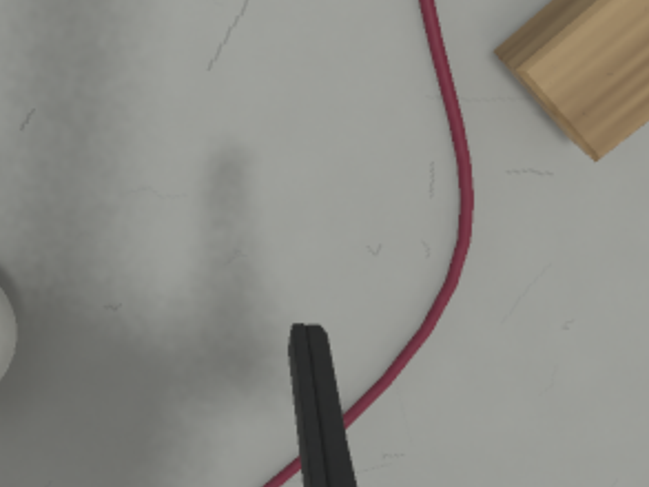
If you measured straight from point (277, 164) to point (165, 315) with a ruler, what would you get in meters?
0.05 meters

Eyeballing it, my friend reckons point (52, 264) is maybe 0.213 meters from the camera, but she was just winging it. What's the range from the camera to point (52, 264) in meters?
0.203 meters

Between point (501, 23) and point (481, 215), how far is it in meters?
0.048 meters

